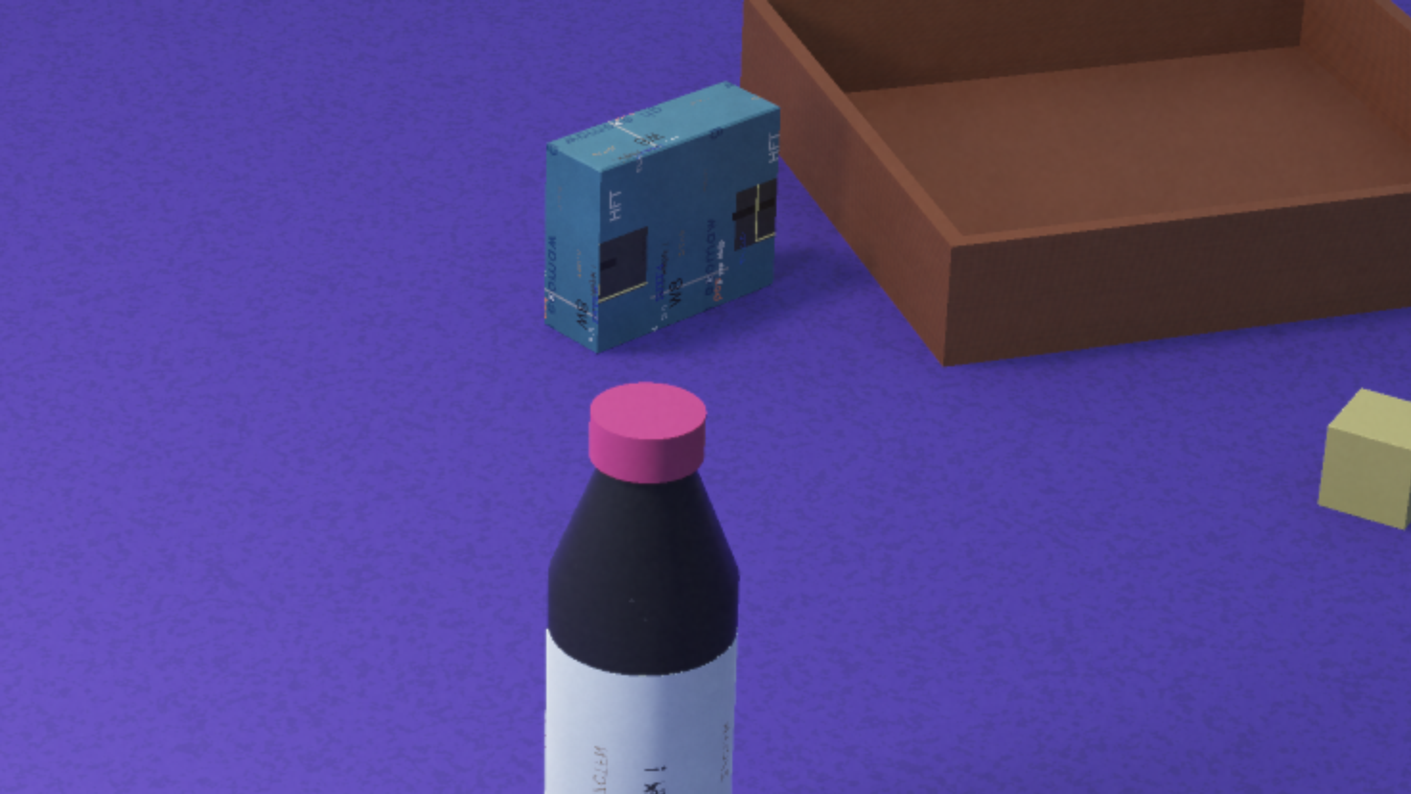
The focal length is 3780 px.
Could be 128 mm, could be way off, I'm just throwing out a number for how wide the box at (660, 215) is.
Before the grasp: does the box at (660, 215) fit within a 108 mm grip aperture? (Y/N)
Y.
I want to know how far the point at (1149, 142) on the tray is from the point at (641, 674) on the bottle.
About 583 mm.
